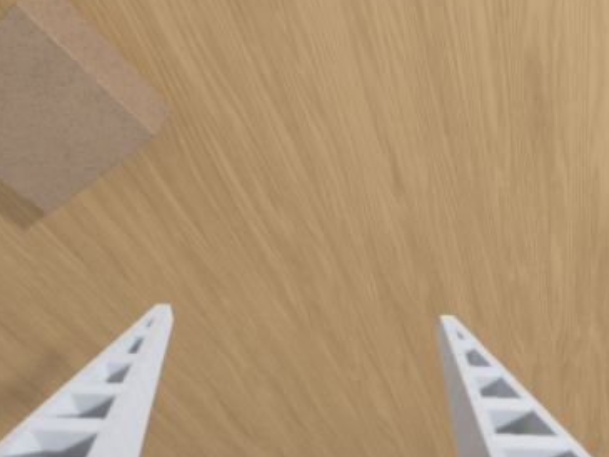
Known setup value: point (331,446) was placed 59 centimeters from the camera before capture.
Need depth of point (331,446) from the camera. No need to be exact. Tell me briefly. 59 centimeters, going by the figure you gave.
